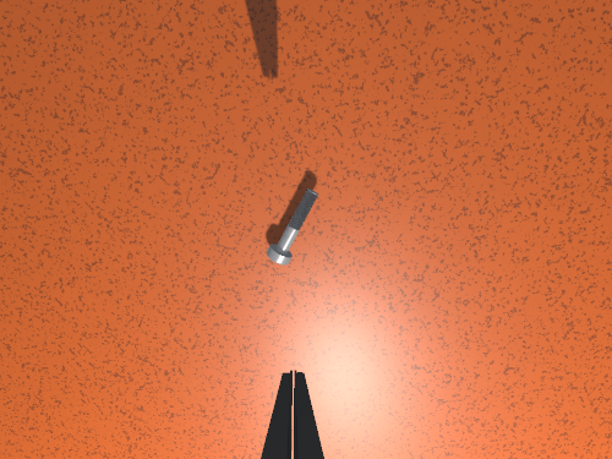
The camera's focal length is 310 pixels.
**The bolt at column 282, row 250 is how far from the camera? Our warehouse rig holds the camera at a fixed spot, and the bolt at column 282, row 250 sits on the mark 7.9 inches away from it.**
7.9 inches

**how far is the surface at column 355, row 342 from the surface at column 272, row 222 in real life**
4.3 inches

